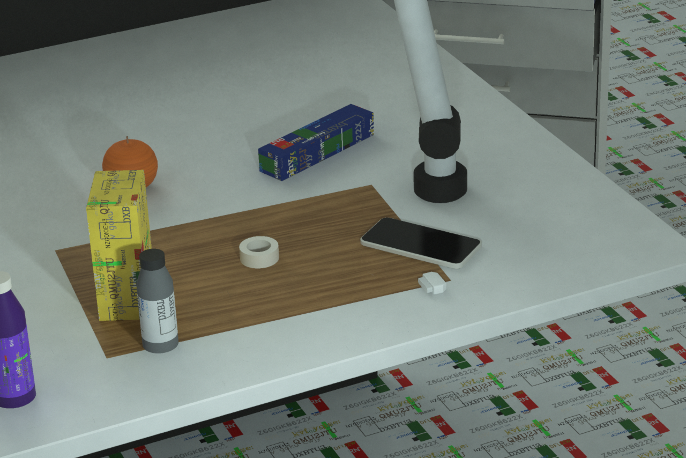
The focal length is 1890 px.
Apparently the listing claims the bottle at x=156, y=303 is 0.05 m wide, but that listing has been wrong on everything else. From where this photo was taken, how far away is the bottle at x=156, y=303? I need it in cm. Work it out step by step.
Physical span ≈ 4.3 cm
Opposite edges: (138, 302), (174, 299)
Apparent span = √((174 − 138)² + (302 − 299)²) = 36 px
Depth = focal length × physical span / apparent span = 1890 × 4.3 / 36 = 225.8 cm
